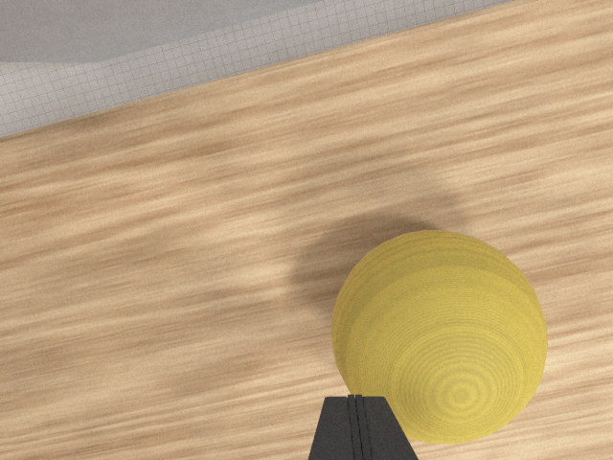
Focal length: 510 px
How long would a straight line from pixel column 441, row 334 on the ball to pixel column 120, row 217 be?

12.4 cm

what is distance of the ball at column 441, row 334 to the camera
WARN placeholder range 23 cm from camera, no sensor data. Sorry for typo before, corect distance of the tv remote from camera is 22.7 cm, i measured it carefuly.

13.3 cm

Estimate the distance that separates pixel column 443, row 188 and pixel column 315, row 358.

8.5 cm

